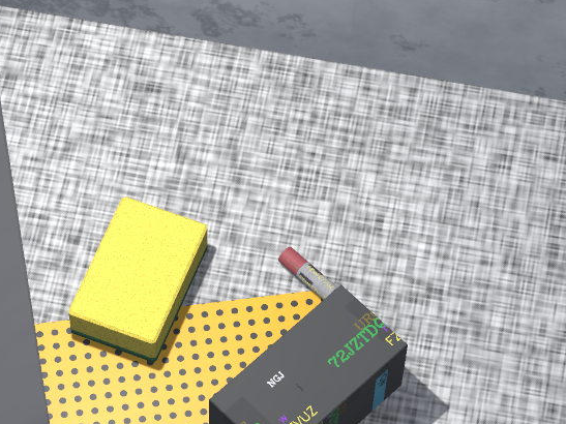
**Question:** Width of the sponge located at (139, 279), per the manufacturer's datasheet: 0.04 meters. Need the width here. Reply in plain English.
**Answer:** It's 0.04 meters, as stated.

